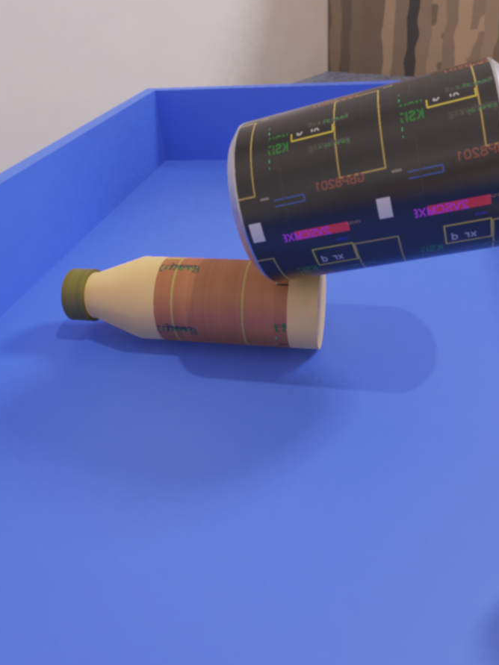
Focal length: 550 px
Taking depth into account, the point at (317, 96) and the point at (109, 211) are 9 in apart.
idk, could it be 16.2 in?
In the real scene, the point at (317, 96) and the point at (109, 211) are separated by 9 in, point to point.
